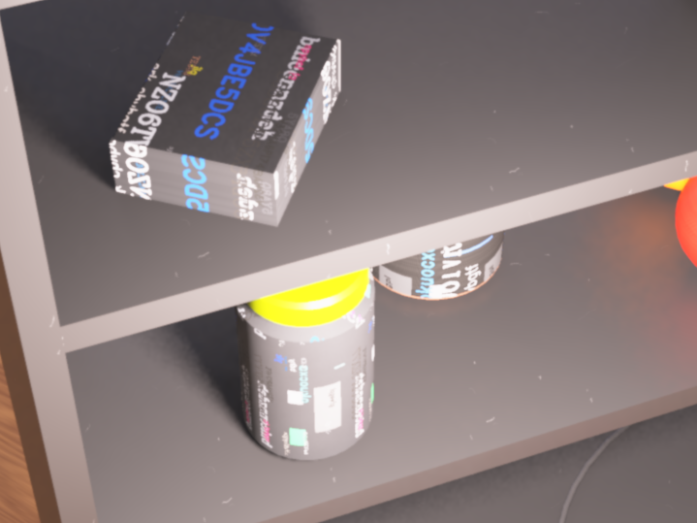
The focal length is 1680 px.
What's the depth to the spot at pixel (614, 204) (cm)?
88.7

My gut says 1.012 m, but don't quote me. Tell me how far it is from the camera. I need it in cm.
88.7

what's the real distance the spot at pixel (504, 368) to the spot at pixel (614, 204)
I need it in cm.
12.8

